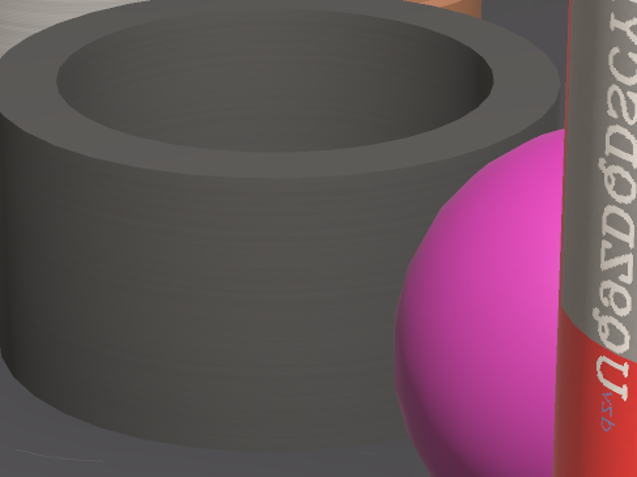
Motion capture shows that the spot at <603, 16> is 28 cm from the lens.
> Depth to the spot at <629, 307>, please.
That's 28.7 cm.
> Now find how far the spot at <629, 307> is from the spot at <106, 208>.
Straight line: 13.8 cm.
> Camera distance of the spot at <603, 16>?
It's 28 cm, as stated.
